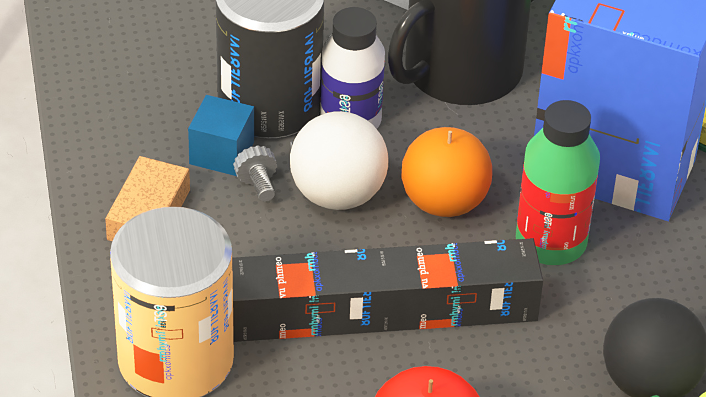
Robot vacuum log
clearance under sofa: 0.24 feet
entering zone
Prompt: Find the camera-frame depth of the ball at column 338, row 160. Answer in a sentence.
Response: The ball at column 338, row 160 is at a depth of 5.1 feet.

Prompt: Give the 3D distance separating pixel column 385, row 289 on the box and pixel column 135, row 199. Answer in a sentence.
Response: Going straight from pixel column 385, row 289 on the box to pixel column 135, row 199 covers 0.6 feet.

